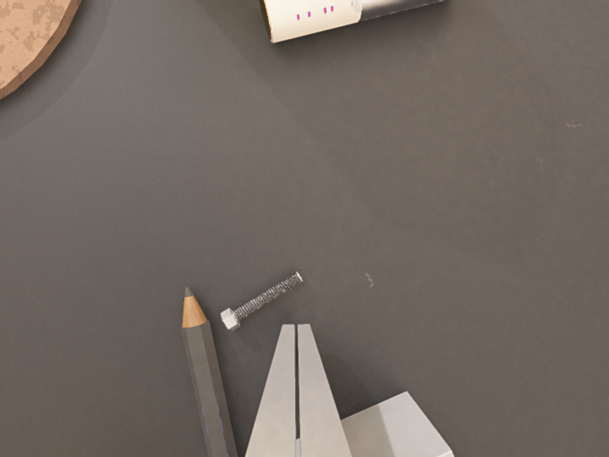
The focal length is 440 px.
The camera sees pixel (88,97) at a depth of 10.9 cm.
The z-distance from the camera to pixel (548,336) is 12.2 cm.
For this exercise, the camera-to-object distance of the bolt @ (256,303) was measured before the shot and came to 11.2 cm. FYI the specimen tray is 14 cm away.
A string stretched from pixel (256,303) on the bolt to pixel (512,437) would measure 8.1 cm.
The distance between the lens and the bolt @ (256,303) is 11.2 cm.
